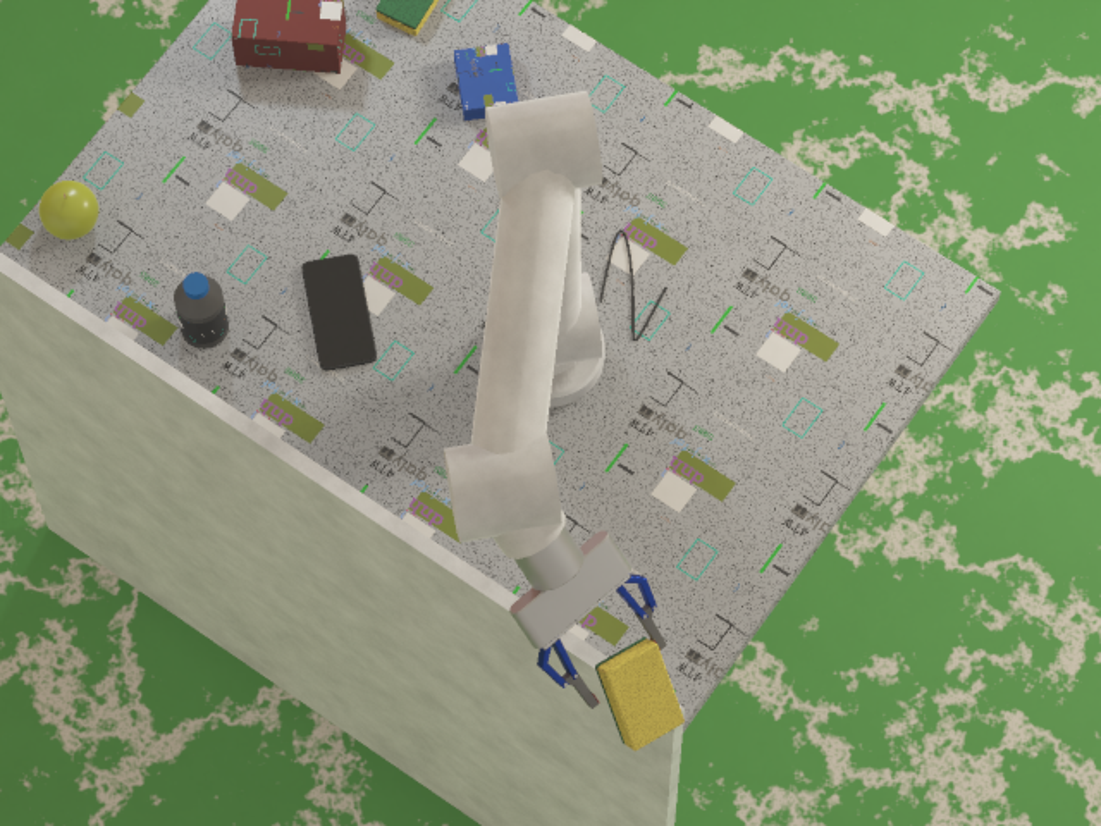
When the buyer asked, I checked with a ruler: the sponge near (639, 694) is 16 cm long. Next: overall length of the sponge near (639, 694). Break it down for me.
True size = 16.0 cm (from the question)
No estimate is needed, so the answer is 16.0 cm.
